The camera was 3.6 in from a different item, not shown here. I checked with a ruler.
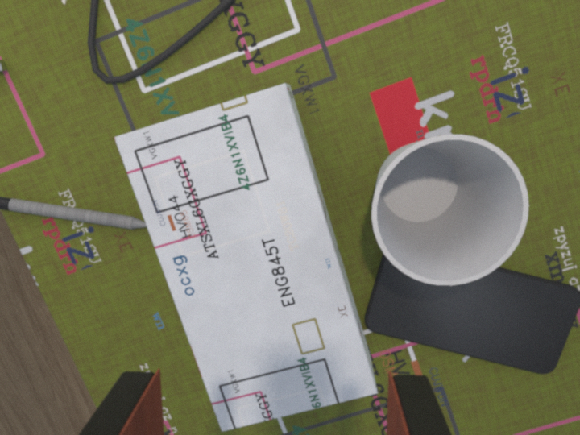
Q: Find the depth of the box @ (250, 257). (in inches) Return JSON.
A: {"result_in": 14.9}
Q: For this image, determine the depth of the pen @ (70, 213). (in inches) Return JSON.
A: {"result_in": 17}
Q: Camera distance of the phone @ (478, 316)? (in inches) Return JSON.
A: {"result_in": 17.1}
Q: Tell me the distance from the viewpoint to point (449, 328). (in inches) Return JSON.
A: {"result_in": 17.3}
